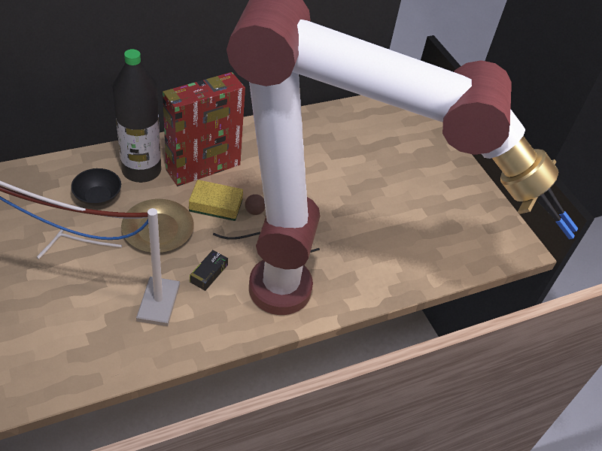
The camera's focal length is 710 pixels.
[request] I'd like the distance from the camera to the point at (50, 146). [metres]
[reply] 1.84 m from the camera.
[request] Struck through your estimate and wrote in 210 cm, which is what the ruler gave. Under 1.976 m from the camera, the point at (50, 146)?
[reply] no
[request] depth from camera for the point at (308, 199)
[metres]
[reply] 1.478 m.
